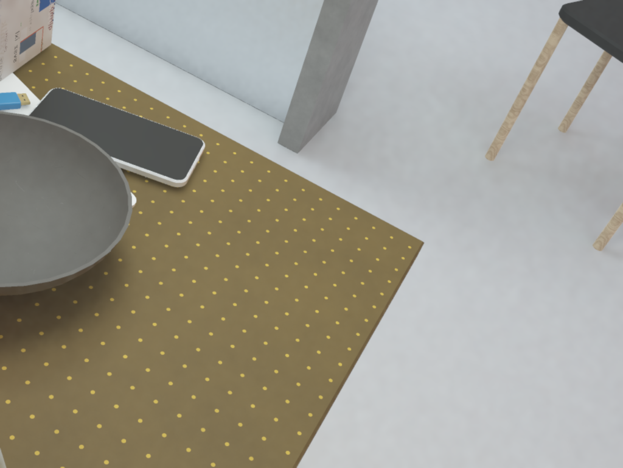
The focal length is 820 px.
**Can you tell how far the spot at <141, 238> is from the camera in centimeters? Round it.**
68 cm.

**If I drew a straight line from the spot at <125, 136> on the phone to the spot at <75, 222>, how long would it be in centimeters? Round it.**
13 cm.

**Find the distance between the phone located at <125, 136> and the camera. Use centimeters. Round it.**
76 cm.

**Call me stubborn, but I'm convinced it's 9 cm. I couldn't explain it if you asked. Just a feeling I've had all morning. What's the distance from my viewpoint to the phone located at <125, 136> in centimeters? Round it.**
76 cm.

